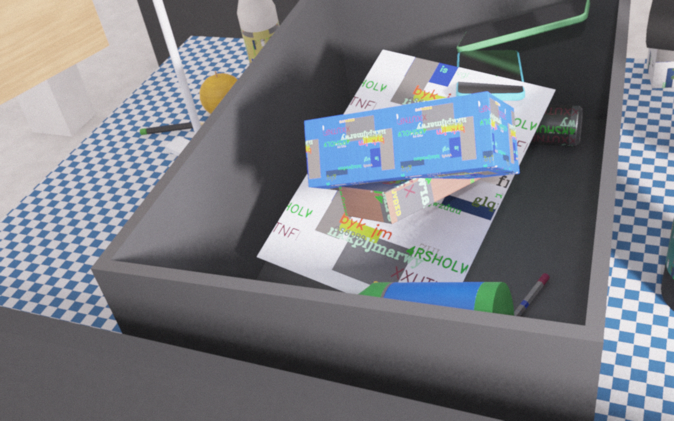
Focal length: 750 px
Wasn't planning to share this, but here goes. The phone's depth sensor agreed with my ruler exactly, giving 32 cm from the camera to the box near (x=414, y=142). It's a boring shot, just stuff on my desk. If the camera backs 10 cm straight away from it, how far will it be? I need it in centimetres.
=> 42
